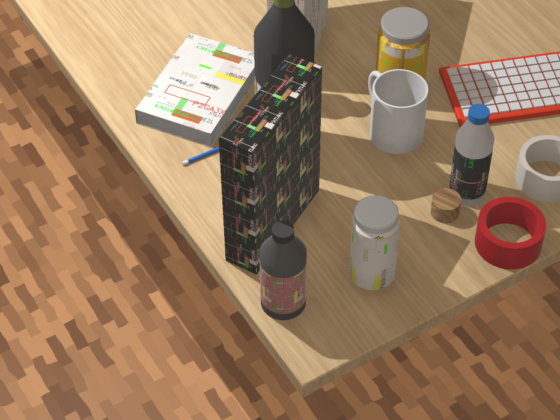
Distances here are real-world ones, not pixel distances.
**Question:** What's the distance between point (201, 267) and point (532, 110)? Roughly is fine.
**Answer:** Approximately 95 centimetres

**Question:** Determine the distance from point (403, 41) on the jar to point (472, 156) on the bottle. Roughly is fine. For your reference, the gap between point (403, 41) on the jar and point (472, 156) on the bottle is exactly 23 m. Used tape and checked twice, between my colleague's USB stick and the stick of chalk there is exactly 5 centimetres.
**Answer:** I think there's been a mix-up: it looks like 23 centimetres, not 23 m.

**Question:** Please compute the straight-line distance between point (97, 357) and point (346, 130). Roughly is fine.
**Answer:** Approximately 85 centimetres

